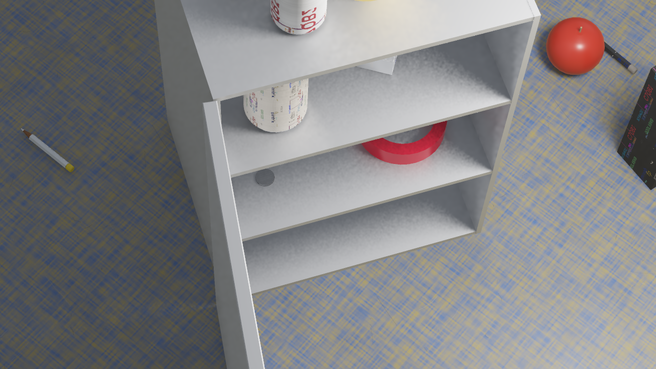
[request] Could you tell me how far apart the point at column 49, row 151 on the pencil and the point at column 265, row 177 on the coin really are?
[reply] 0.33 meters.
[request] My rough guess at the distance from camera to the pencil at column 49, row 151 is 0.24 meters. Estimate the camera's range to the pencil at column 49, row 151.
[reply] 2.01 meters.
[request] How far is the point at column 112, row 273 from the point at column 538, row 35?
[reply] 0.64 meters.
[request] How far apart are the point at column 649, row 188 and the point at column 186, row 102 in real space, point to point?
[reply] 0.62 meters.
